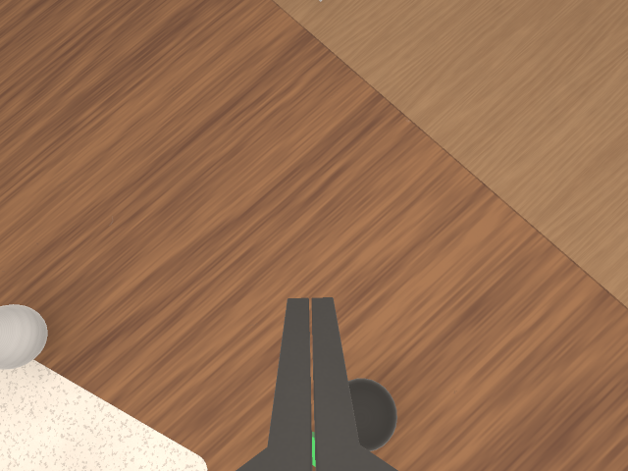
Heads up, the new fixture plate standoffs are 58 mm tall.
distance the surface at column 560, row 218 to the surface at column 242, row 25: 1121 mm
